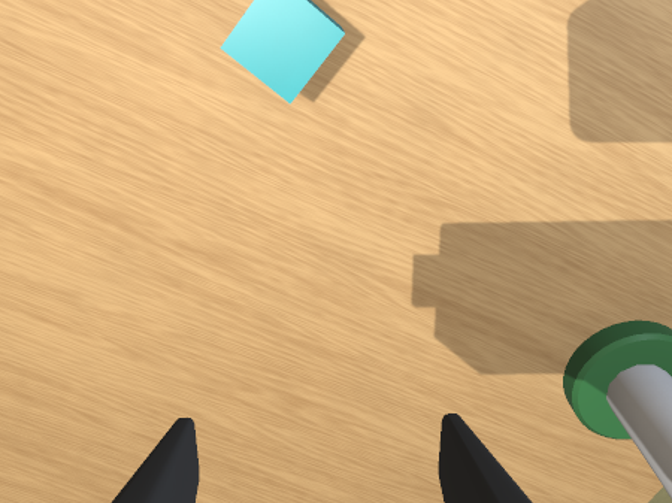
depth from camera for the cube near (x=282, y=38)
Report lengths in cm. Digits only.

30.8

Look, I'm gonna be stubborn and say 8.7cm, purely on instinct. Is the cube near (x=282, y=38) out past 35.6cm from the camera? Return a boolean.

false

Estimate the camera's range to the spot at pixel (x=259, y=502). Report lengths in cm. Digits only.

49.4

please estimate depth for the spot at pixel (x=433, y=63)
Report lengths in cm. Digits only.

35.9

